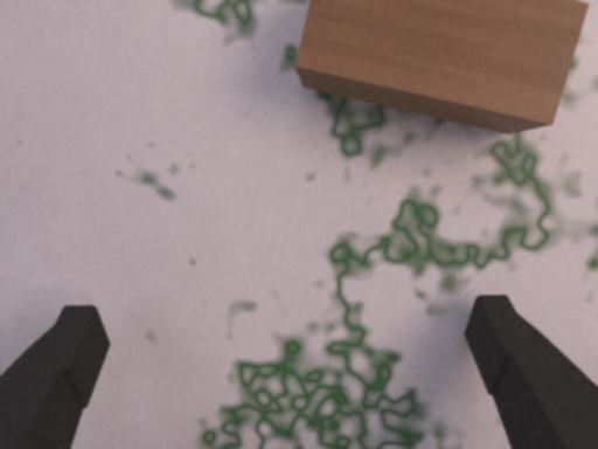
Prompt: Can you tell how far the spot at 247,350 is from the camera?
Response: 14.7 centimetres

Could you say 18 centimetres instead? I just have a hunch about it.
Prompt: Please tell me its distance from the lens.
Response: 14.7 centimetres

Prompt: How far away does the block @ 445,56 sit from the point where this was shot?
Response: 10.6 centimetres

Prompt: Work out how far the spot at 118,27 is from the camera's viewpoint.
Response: 13.8 centimetres

